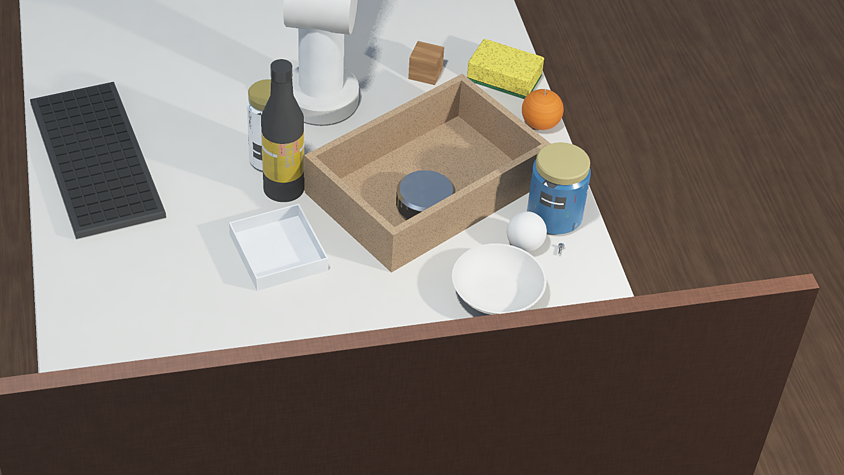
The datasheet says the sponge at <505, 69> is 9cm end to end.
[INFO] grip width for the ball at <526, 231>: 4cm
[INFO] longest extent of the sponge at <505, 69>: 9cm
